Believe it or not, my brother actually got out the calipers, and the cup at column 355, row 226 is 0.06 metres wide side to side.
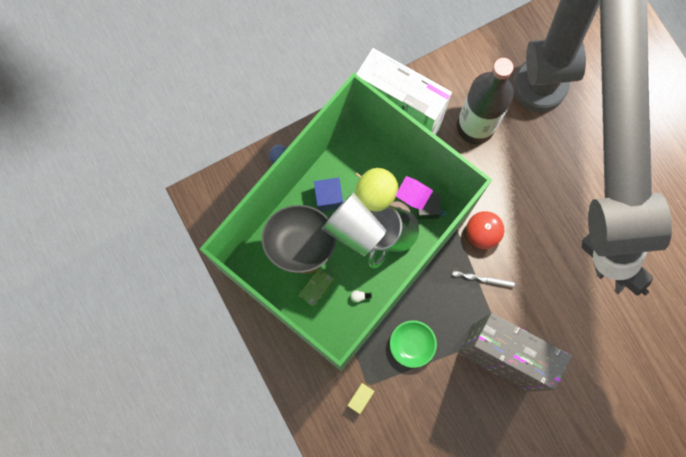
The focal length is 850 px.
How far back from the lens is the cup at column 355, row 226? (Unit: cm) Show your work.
Physical size ≈ 6.0 cm (your figure)
Endpoints: (337, 210), (375, 243)
Size in pixels = √((375 − 337)² + (243 − 210)²) = 50 px
Distance = focal length × physical size ÷ size in pixels = 850 × 6.0 ÷ 50 = 102.0 cm
